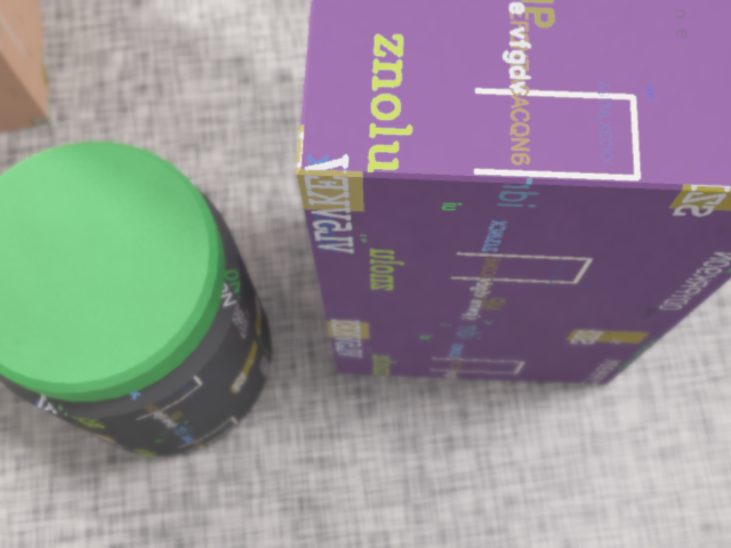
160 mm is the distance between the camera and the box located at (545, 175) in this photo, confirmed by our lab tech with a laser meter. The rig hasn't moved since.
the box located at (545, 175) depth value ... 160 mm
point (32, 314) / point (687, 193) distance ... 153 mm
